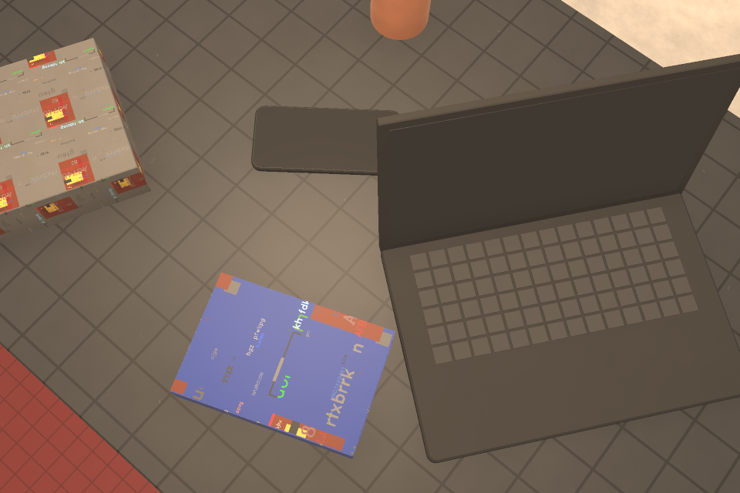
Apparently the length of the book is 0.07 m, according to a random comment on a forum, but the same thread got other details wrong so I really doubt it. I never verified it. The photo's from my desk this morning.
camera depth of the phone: 0.84 m
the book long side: 0.18 m
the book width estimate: 0.12 m
